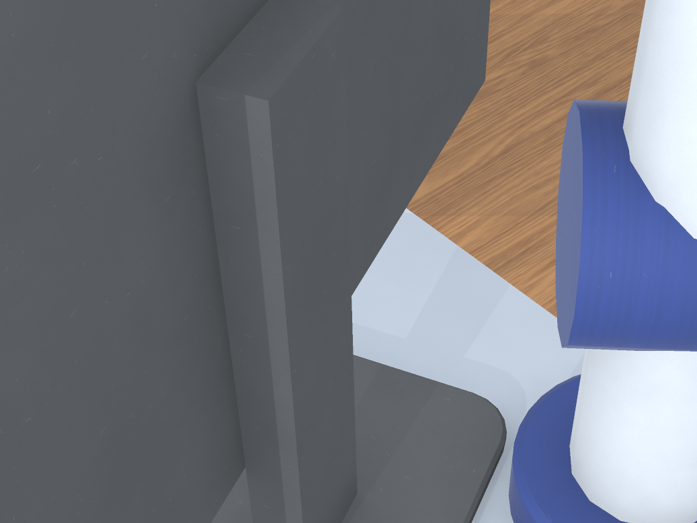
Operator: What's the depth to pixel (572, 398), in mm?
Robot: 614
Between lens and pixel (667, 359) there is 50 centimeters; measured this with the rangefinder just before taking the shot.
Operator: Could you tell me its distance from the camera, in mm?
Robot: 500
